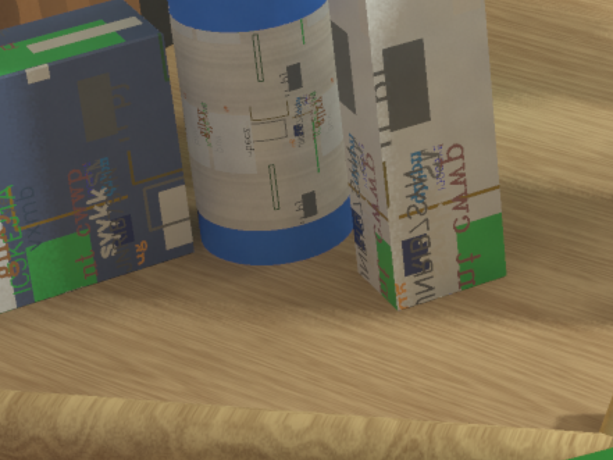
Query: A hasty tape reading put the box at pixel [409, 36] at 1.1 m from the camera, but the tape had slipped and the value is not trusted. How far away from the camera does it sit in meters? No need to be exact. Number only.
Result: 0.88
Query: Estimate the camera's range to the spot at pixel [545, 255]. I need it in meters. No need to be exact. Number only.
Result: 0.95
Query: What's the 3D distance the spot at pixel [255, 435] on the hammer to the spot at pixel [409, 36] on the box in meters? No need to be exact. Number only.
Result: 0.15
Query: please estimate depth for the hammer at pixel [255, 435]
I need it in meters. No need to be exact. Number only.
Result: 0.82
